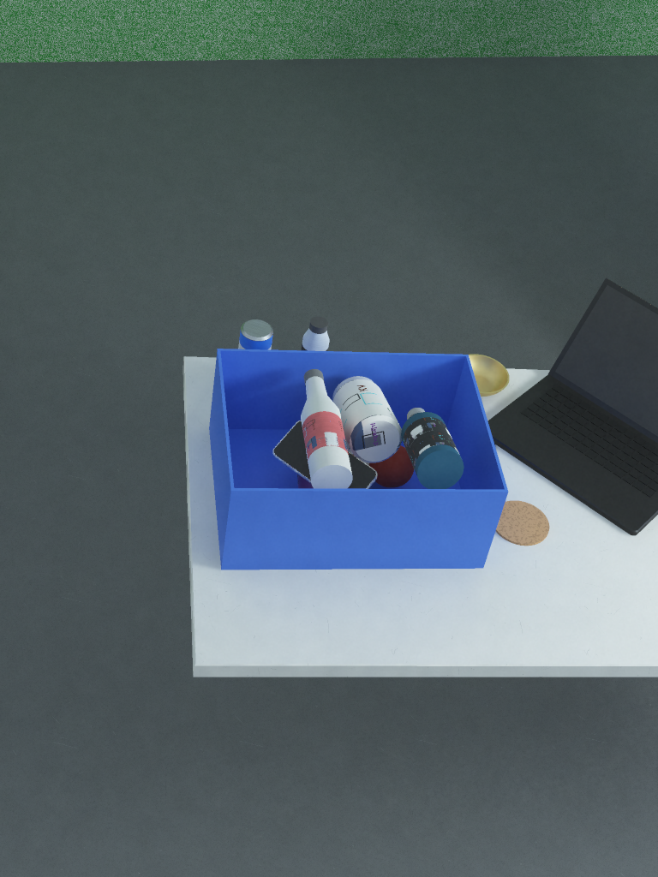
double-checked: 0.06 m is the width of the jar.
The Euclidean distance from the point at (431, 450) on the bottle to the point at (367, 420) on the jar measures 0.1 m.
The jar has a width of 0.06 m.
